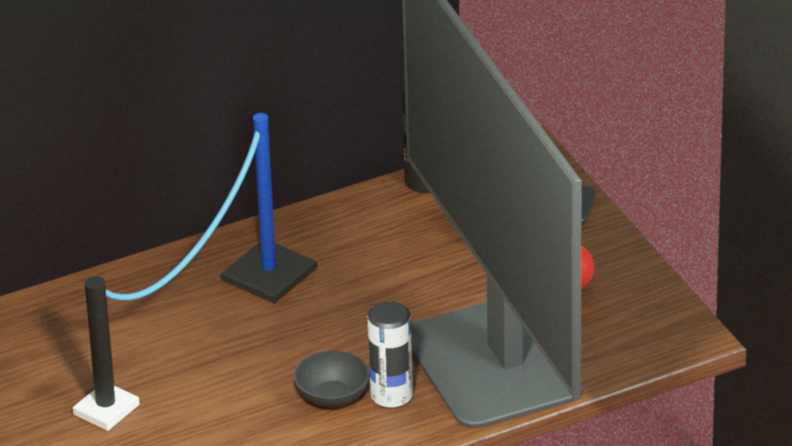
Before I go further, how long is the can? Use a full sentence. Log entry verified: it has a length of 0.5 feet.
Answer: The true length of the can, not its pixel size, is 0.5 feet.
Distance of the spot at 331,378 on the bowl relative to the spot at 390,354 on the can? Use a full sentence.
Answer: Going straight from the spot at 390,354 on the can to the spot at 331,378 on the bowl covers 0.5 feet.
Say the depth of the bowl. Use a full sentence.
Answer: The bowl has a depth from the camera of 18.9 feet.
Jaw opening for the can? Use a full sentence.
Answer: The span of the can from edge to edge is 0.2 feet.
